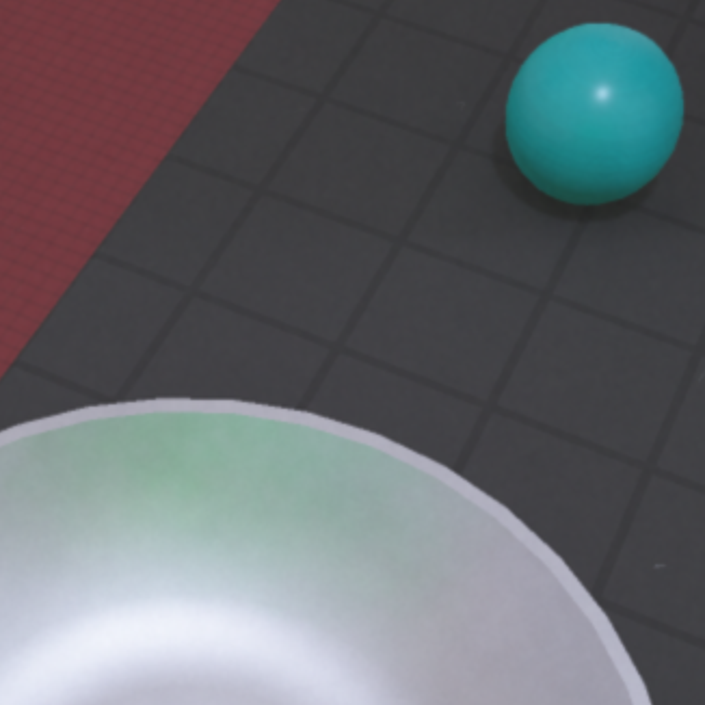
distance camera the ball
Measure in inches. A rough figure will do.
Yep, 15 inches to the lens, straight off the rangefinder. 15
